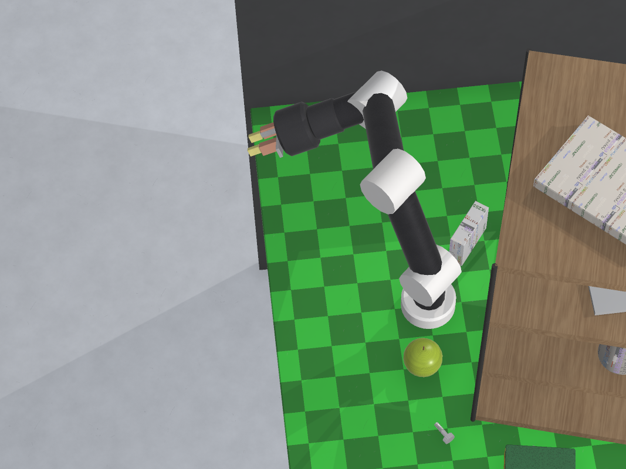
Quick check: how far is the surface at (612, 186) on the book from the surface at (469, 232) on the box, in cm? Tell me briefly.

That's roughly 54 cm.

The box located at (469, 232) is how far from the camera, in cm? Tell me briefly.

Around 310 cm.

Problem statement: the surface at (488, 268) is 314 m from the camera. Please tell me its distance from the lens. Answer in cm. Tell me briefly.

314 m can't be right. It looks like about 314 cm.

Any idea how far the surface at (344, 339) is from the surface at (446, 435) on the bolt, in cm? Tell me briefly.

approx 25 cm

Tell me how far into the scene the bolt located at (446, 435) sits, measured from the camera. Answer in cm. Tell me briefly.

It's roughly 297 cm from the lens.

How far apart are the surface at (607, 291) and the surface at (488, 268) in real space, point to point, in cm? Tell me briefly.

My estimate is 46 cm.

